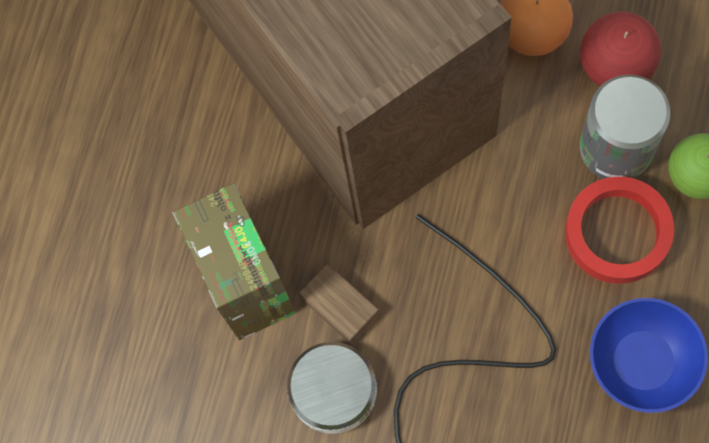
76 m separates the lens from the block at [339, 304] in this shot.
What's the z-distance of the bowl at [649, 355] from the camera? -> 1.373 m
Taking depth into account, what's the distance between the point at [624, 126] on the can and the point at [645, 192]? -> 0.098 m
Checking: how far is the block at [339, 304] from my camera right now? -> That 76 m doesn't fit this picture. I'd estimate 1.38 m.
